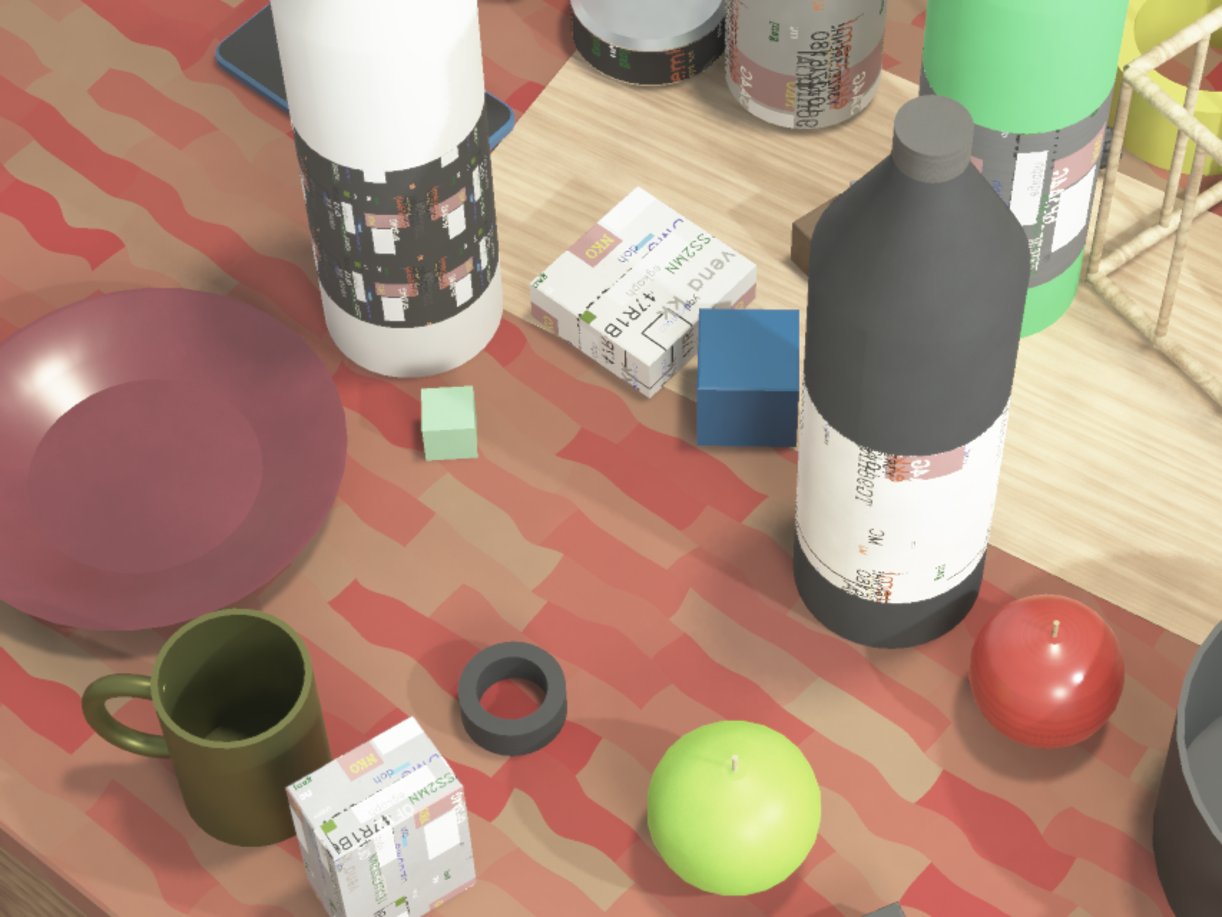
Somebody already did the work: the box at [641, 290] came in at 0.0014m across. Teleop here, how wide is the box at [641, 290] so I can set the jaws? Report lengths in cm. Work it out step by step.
0.0014m can't be right, so I'll go by the picture.
Depth ≈ 141.0 cm
Edges: (580, 350), (705, 231)
Size in pixels = √((705 - 580)² + (350 - 231)²) = 173 px
Focal length ≈ 2890 px
Real size = depth · size in pixels / focal length = 141.0 · 173 / 2890 = 8.4 cm
